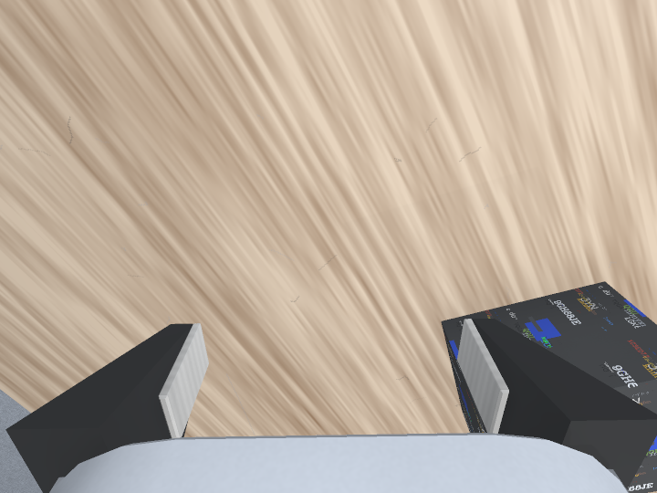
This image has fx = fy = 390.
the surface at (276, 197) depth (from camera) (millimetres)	221
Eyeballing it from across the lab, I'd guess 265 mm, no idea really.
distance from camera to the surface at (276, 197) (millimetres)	221
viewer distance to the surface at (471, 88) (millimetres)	195
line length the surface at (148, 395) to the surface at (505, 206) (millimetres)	206
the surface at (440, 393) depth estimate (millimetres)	289
